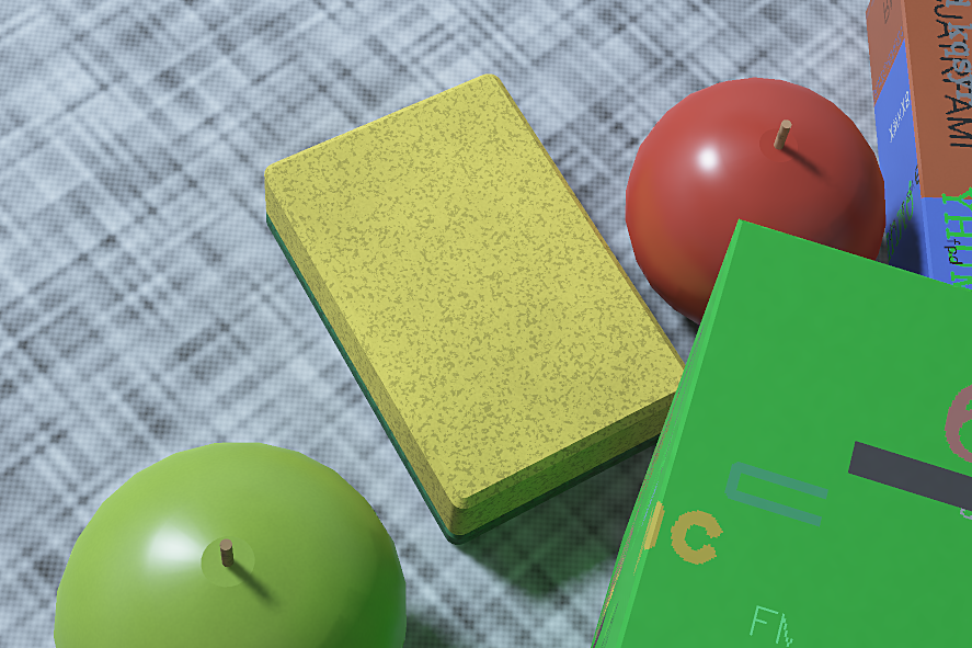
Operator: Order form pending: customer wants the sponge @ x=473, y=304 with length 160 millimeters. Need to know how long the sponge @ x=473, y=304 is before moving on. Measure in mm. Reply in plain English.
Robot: The true length of the sponge @ x=473, y=304, not its pixel size, is 110 millimeters.
